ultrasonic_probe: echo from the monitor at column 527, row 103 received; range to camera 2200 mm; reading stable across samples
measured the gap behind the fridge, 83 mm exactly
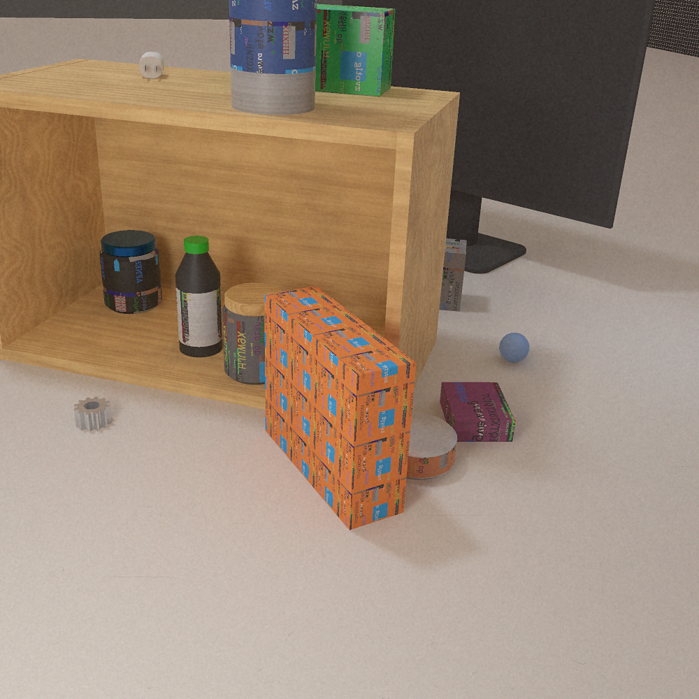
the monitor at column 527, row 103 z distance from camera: 2200 mm
